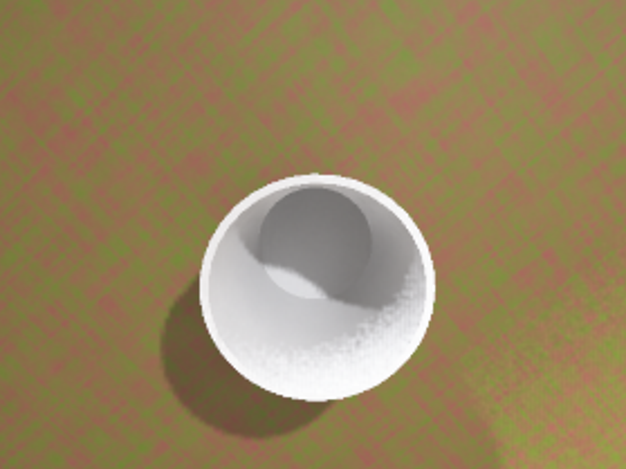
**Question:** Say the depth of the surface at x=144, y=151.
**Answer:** The depth of the surface at x=144, y=151 is 33.3 cm.

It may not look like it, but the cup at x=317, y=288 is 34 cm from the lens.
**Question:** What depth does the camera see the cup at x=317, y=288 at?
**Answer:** The range from the camera to the cup at x=317, y=288 is 34 cm.

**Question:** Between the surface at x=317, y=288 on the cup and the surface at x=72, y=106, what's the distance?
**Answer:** Between the surface at x=317, y=288 on the cup and the surface at x=72, y=106, the distance is 13.9 cm.

